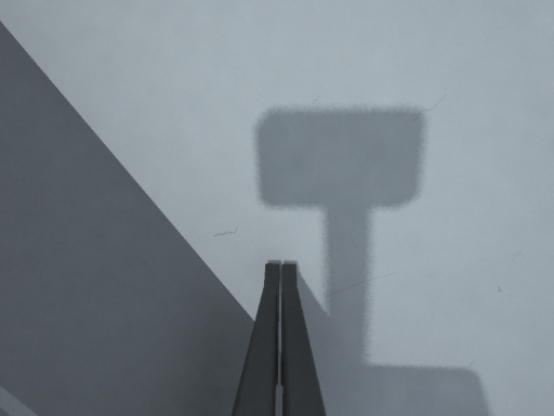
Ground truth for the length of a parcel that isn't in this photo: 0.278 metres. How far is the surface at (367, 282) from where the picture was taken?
about 0.158 metres

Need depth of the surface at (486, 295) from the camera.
about 0.157 metres

